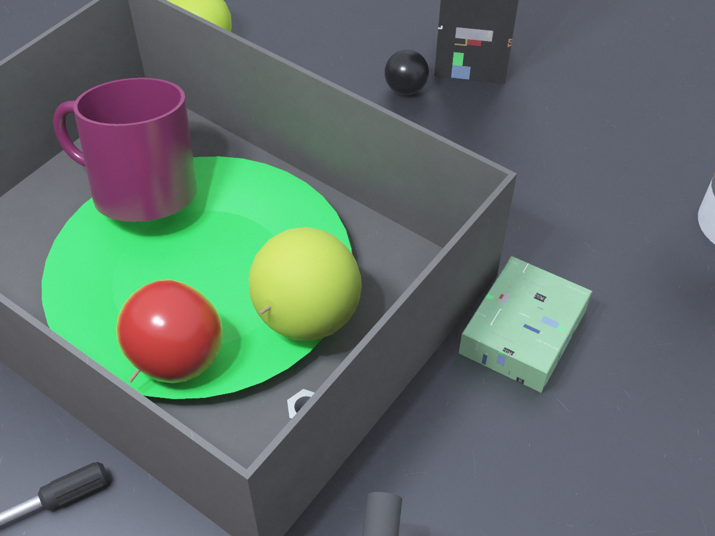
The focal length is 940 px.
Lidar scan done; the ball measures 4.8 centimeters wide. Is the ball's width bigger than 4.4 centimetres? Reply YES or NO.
YES
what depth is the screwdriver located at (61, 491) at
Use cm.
73 centimetres
